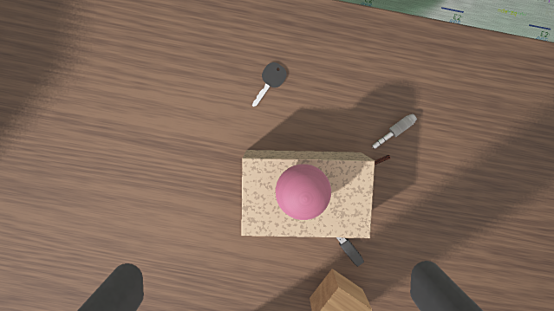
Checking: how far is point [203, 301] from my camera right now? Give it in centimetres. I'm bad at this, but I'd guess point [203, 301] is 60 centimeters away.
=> 51 centimeters
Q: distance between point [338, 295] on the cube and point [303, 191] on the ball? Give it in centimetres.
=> 17 centimeters
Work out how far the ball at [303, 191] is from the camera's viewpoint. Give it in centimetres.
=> 36 centimeters
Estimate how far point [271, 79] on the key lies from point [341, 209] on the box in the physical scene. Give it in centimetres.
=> 18 centimeters
